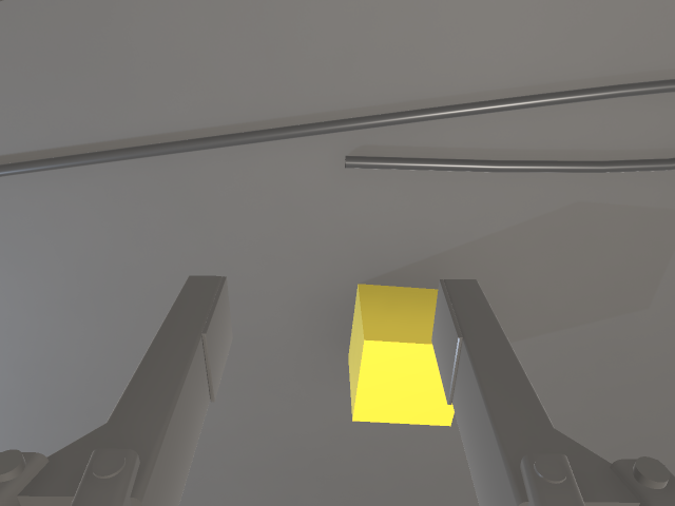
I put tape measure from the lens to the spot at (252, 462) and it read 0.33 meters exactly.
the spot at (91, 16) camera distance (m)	0.21
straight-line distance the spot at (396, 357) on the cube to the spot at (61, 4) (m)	0.2
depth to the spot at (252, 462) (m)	0.33
